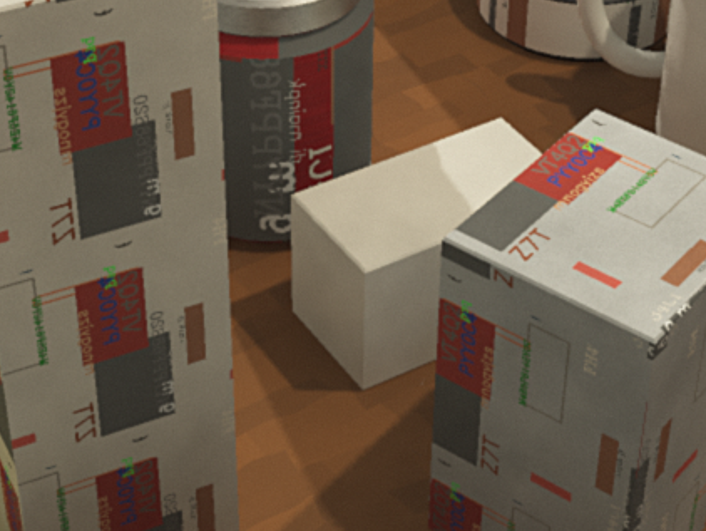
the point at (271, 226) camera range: 69.5 centimeters
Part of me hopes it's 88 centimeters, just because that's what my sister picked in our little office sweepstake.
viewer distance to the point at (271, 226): 69.5 centimeters
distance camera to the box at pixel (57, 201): 48.1 centimeters
